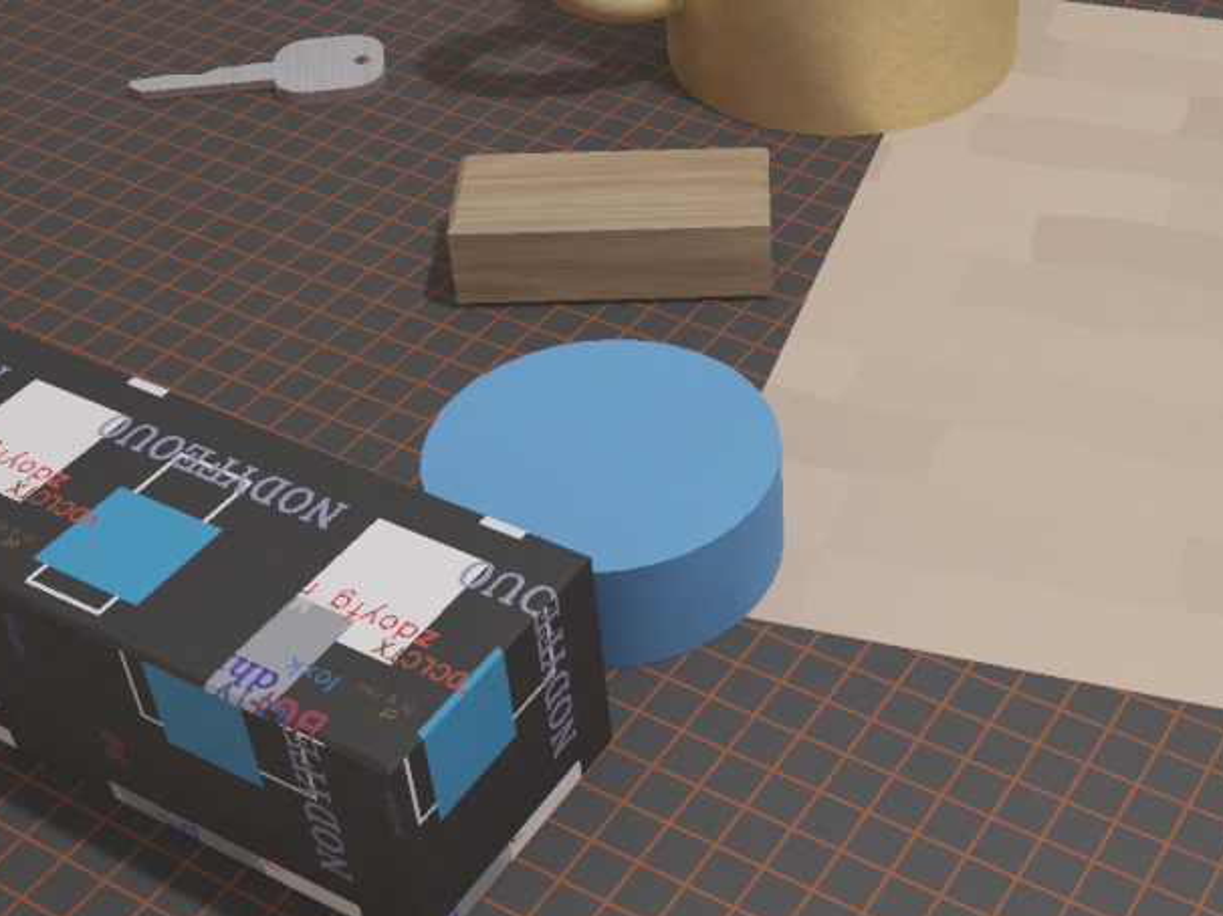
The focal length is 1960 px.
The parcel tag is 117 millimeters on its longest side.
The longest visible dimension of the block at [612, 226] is 61 millimeters.
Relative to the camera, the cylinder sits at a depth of 310 millimeters.
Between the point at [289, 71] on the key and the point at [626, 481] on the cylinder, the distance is 187 millimeters.
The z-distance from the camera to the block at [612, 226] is 370 millimeters.
